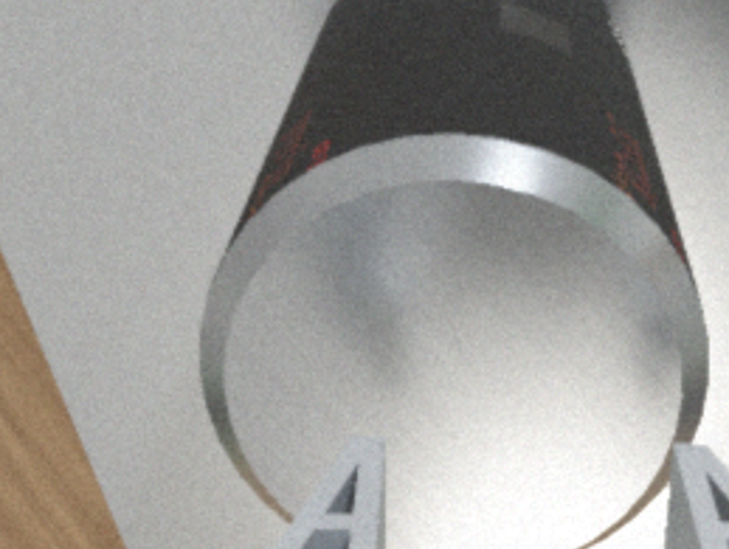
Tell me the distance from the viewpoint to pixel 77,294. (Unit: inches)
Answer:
about 12.2in
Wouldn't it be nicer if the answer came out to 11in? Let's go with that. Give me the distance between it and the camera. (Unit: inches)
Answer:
about 12.2in
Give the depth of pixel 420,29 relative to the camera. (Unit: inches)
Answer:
about 7.9in
